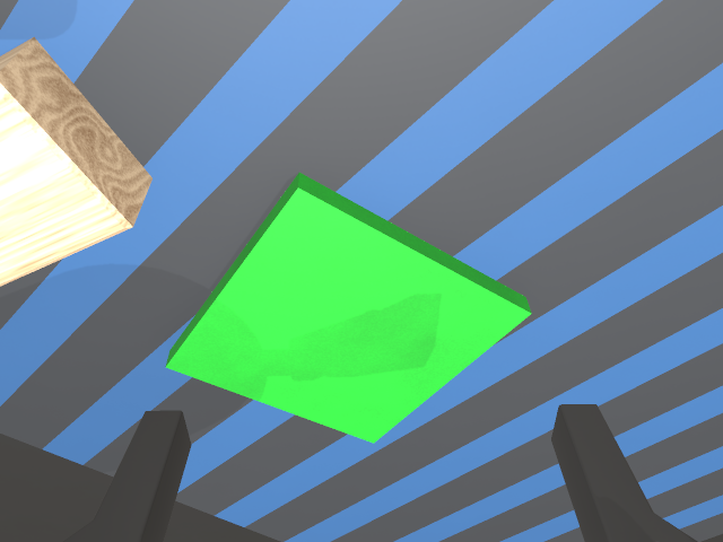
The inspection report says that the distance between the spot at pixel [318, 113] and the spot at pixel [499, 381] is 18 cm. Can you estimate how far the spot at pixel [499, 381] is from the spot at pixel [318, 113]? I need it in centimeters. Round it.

18 cm

